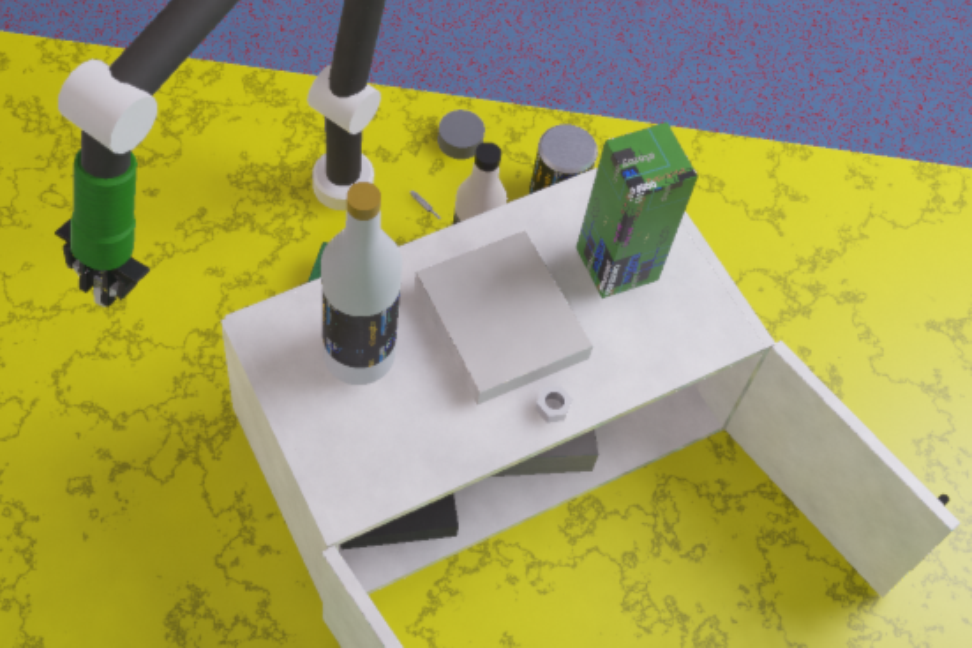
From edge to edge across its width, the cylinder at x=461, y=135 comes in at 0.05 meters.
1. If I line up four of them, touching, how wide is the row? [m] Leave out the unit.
0.2
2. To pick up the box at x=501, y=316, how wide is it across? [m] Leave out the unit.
0.11
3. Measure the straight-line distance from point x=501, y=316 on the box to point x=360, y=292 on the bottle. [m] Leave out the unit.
0.19
